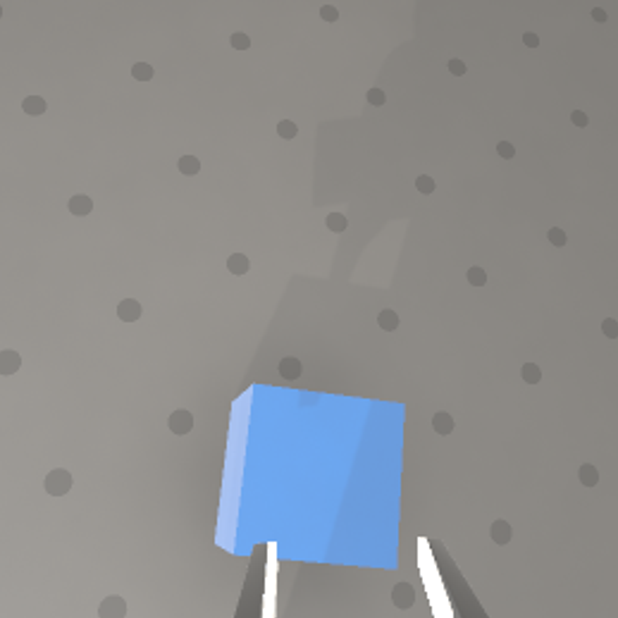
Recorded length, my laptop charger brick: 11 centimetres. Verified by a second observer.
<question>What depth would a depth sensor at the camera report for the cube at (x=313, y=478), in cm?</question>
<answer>about 23 cm</answer>
